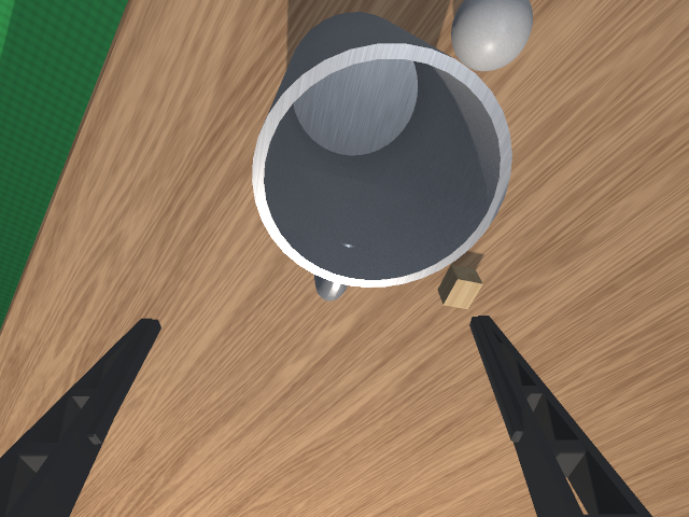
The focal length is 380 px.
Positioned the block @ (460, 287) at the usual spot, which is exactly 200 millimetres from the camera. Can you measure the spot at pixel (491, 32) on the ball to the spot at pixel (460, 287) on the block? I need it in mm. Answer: 118 millimetres
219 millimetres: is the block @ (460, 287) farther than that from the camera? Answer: Nope
